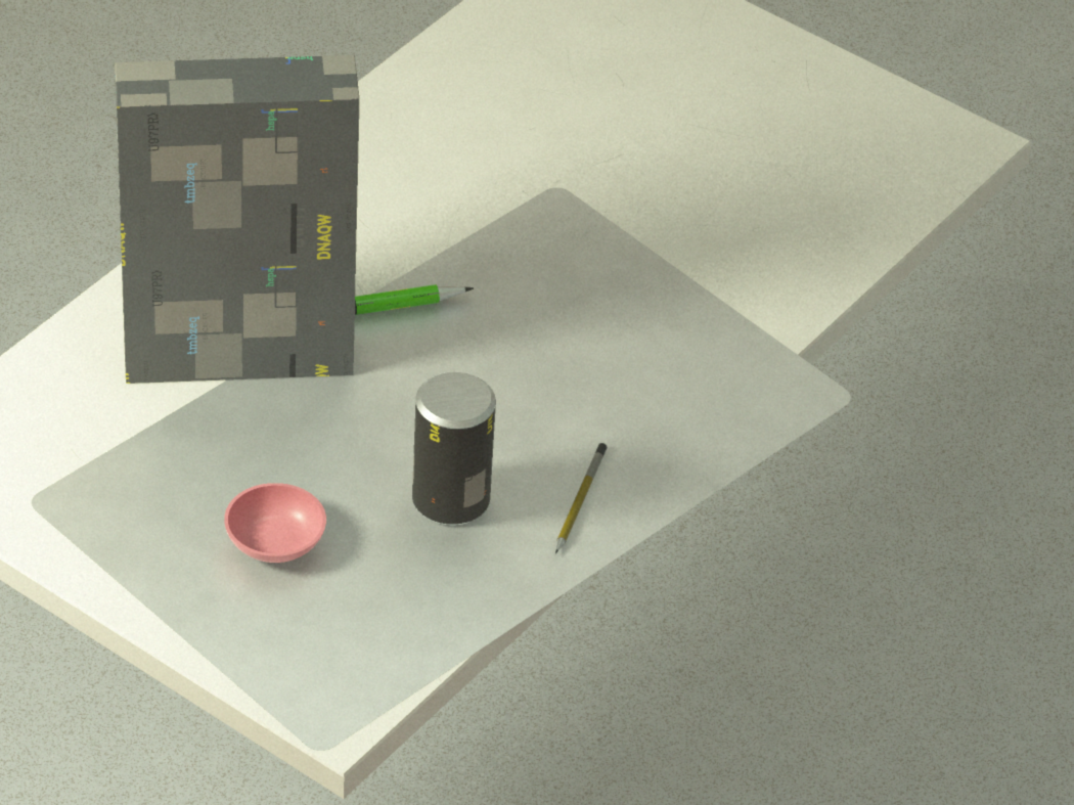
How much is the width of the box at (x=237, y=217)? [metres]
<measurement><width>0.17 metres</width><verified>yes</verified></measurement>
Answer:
It's 0.17 metres.
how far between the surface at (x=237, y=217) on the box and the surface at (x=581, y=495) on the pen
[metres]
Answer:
Straight line: 0.32 metres.
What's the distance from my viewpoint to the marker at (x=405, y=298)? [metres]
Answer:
The camera is 3 metres from the marker at (x=405, y=298).
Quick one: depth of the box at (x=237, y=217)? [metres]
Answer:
The depth is 2.84 metres.
